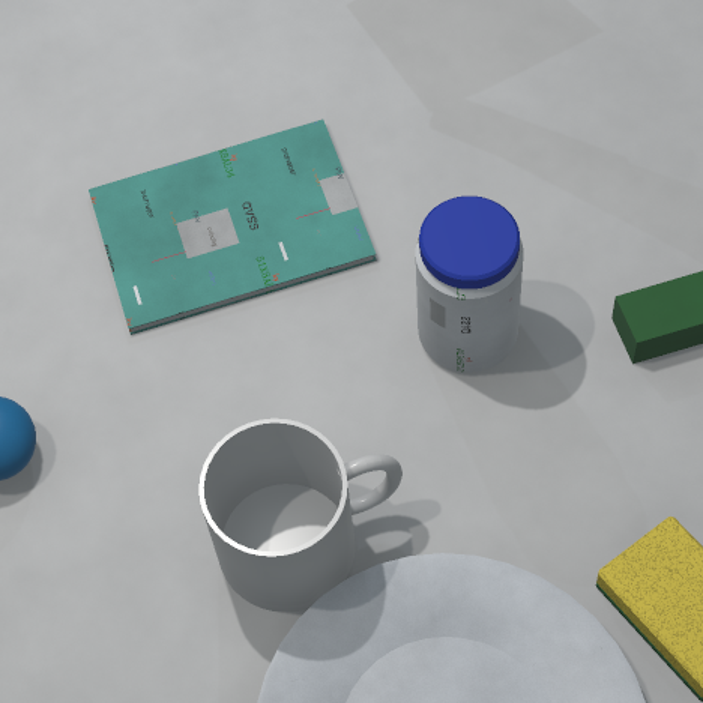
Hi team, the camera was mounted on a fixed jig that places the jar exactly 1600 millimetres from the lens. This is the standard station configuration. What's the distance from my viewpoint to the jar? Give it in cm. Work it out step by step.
Depth ≈ 160.0 cm (as stated)
So the depth is 160.0 cm.
